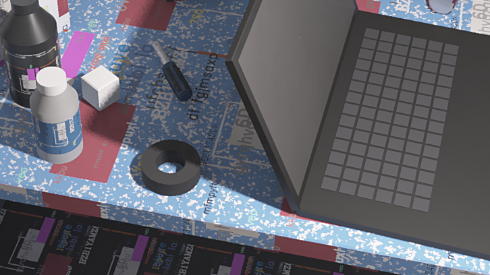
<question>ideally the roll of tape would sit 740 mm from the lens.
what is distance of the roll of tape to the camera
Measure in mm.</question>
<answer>1101</answer>
